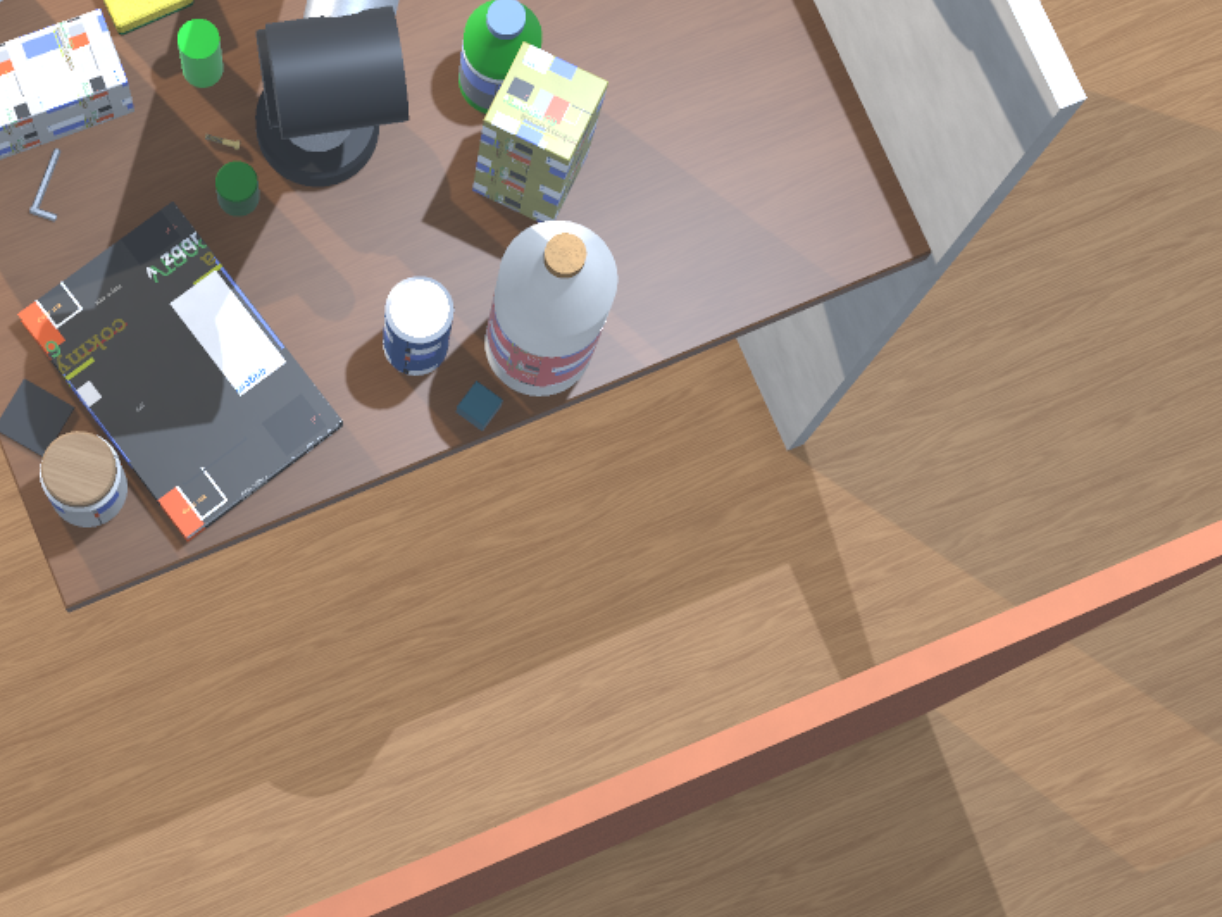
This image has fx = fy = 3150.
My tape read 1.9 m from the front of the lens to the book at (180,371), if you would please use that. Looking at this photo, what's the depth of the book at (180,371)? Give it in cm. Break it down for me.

Distance from the camera = 190.0 cm (from the question)
Answer: 190.0 cm
